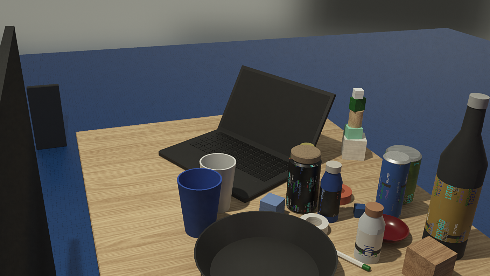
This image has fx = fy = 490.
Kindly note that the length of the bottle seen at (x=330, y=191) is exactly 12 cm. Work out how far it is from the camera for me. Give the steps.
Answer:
Real size ≈ 12.0 cm (from the question)
Endpoints: (327, 219), (334, 160)
Size in pixels = sqrt((334 - 327)^2 + (219 - 160)^2) = 59 px
Depth = focal length * real size / size in pixels = 490 * 12.0 / 59 = 99.7 cm
